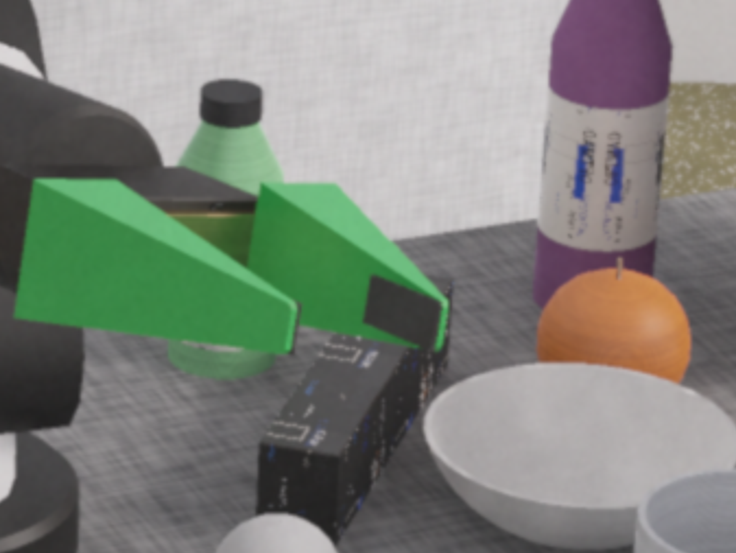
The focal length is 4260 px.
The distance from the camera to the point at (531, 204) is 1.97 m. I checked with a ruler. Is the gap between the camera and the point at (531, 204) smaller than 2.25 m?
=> Yes
